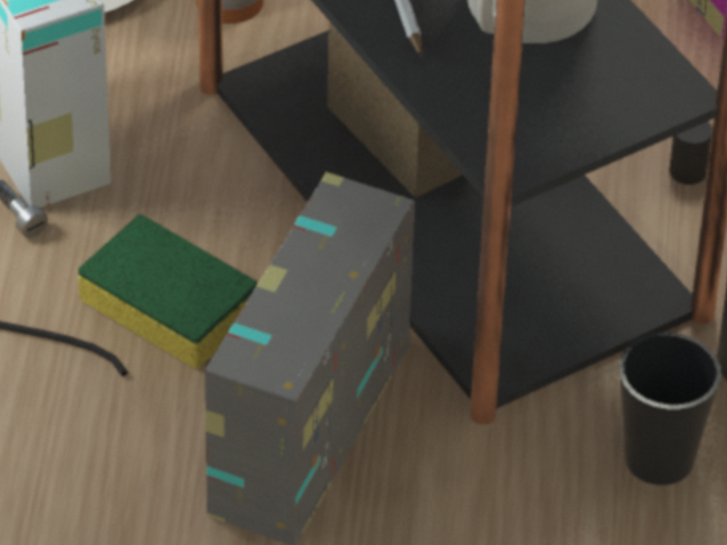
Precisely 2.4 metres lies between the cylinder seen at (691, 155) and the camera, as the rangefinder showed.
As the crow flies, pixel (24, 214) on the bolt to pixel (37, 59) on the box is 0.1 metres.
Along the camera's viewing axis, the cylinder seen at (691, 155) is 2.4 metres out.
